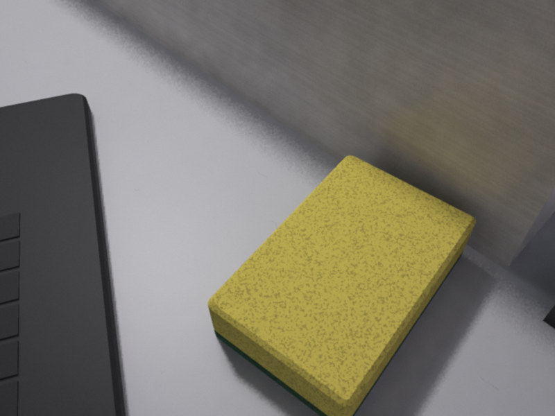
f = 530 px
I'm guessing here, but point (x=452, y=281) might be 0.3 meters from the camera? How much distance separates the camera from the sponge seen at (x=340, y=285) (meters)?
approximately 0.229 meters
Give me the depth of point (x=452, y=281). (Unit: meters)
approximately 0.265 meters
